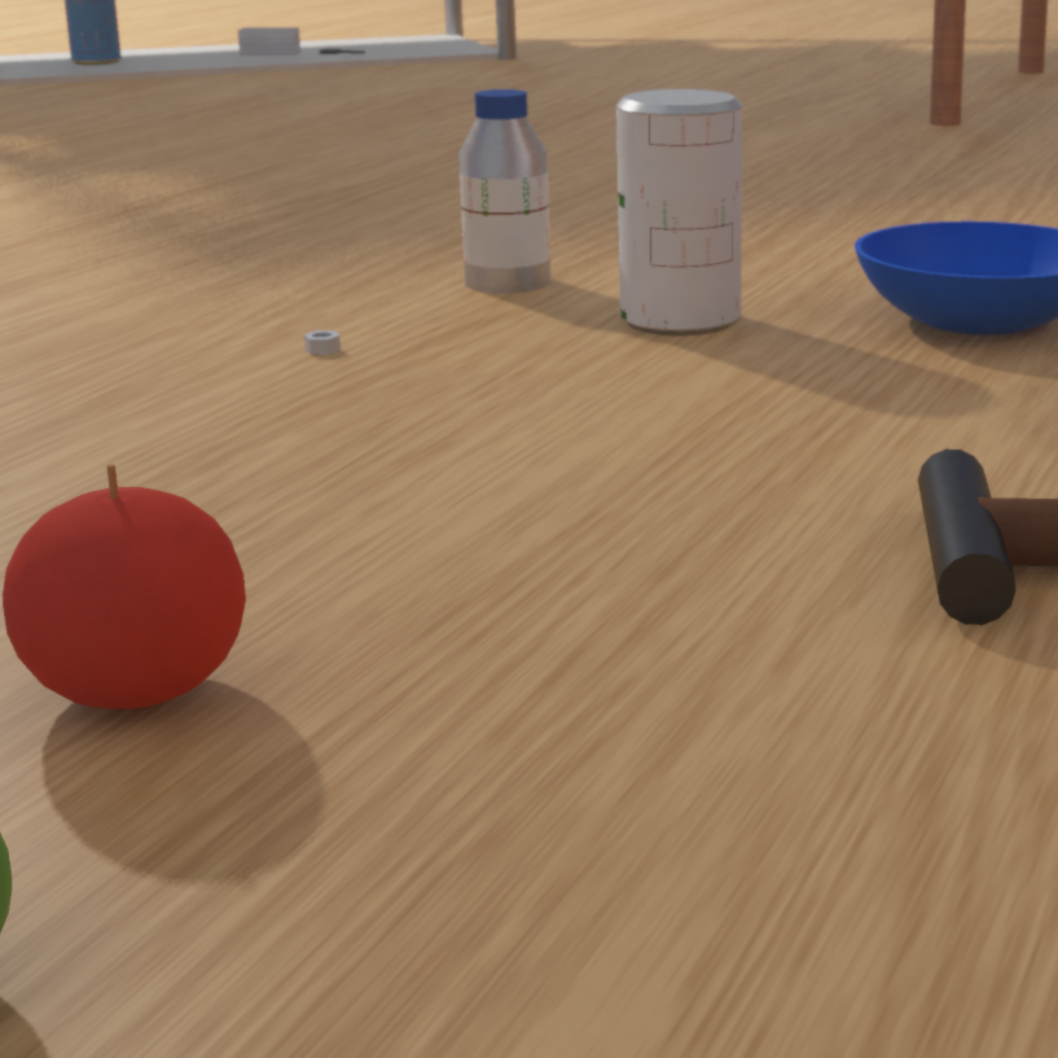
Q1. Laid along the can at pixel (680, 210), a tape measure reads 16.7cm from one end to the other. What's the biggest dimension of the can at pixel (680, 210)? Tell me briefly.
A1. 16.7cm, going by the figure you gave.

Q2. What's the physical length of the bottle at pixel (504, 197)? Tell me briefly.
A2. 15cm.

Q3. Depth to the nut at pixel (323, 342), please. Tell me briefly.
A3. Depth: 124.7cm.

